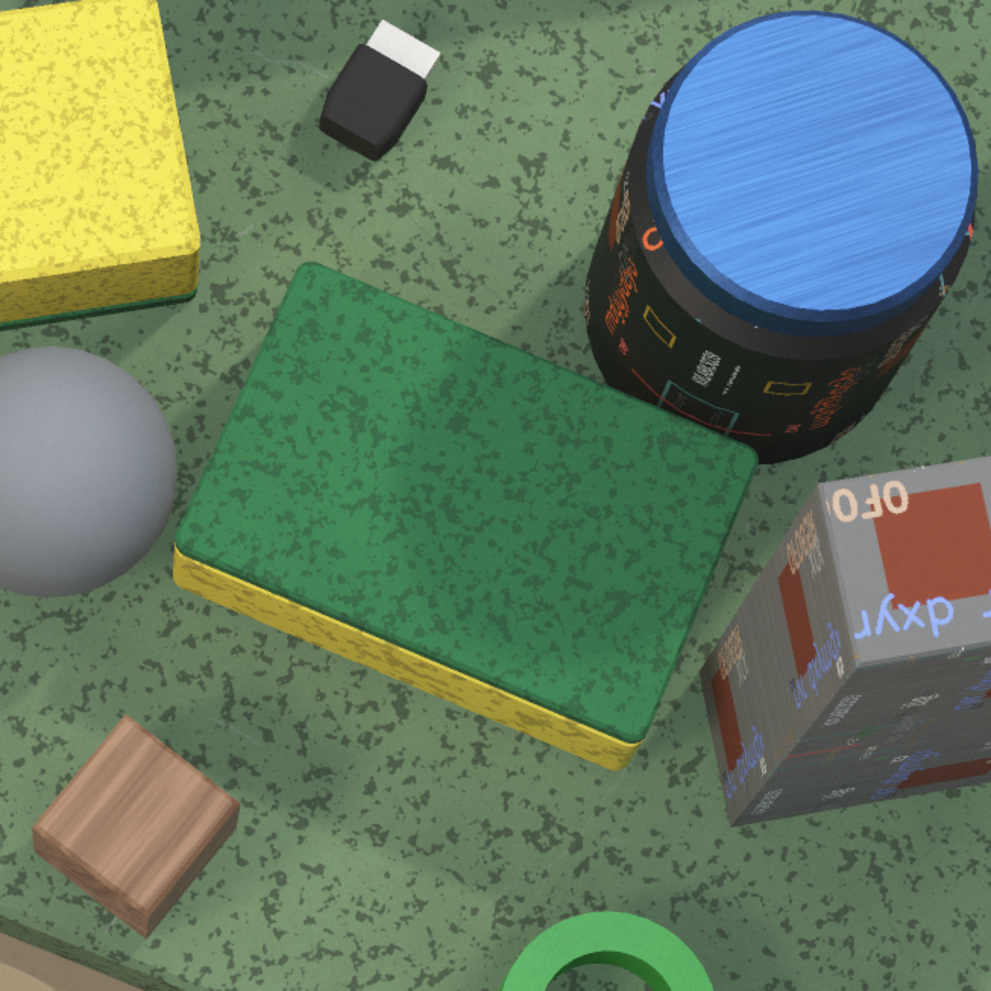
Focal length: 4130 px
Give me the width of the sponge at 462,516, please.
8 centimeters
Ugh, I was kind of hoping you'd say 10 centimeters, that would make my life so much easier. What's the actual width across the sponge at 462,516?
8 centimeters
